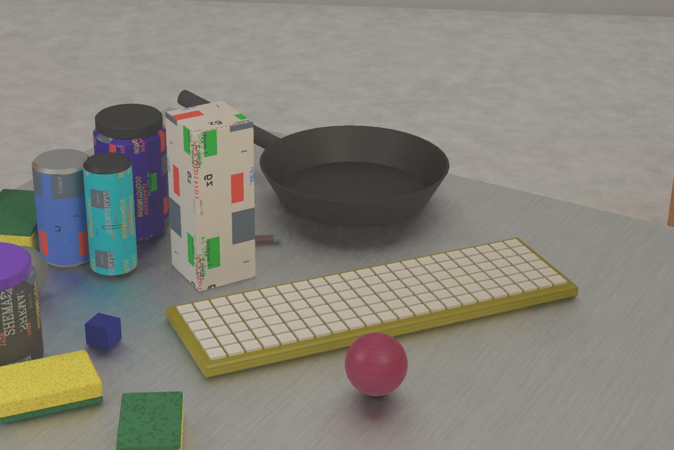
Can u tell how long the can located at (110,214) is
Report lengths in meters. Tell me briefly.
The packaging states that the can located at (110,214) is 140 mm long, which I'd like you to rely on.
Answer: According to the information above, 0.14 m.
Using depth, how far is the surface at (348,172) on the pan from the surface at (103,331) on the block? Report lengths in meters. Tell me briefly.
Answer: 0.51 m
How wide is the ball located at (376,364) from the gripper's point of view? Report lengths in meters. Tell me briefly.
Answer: 0.06 m
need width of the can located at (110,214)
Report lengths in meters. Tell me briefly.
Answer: 0.05 m
